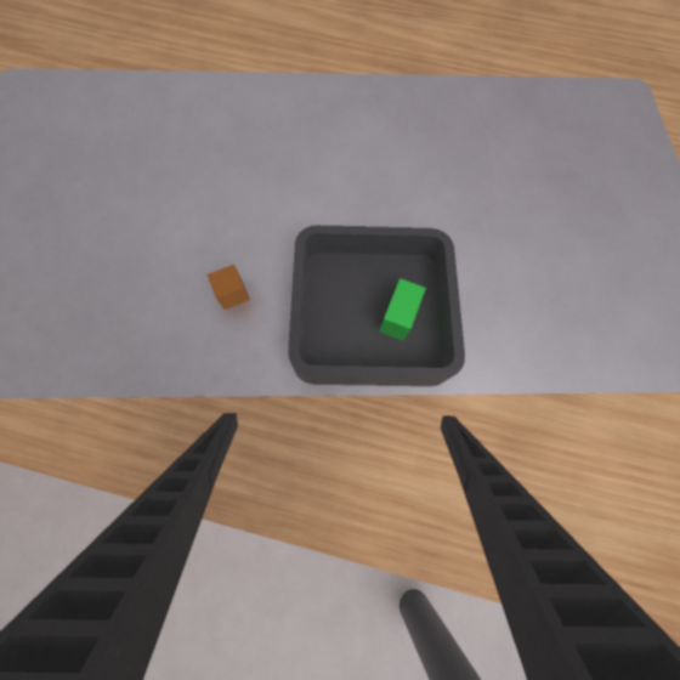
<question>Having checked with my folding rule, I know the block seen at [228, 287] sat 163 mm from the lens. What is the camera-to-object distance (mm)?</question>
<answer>163 mm</answer>
